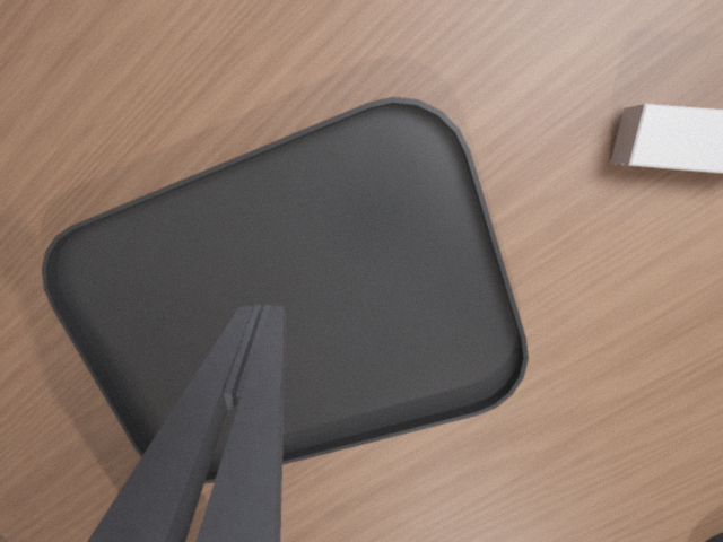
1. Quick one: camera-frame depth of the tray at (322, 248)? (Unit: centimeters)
24.7
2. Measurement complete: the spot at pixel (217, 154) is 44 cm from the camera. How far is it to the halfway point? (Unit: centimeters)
22
